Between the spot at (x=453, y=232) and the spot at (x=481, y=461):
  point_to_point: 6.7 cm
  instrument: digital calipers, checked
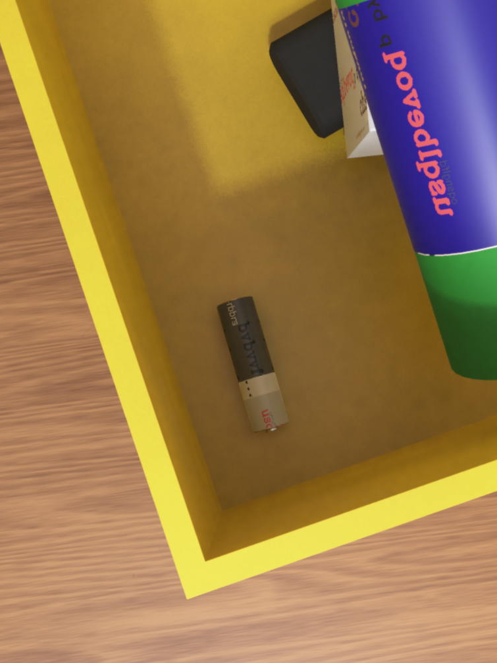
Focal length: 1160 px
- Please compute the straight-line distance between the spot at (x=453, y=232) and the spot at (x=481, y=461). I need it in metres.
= 0.067
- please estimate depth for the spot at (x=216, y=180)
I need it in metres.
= 0.402
